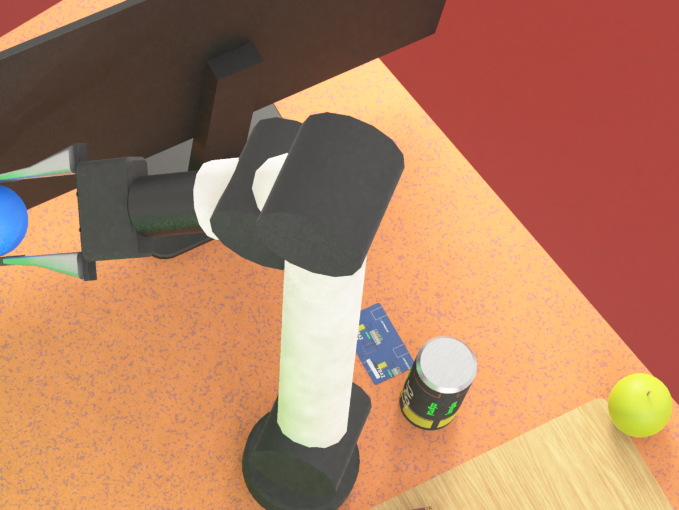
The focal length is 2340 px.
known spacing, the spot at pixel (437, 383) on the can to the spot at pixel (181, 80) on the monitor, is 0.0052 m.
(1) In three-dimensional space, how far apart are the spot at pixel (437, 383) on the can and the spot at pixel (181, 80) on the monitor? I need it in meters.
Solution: That 0.0052 m doesn't fit this picture. I'd estimate 0.42 m.
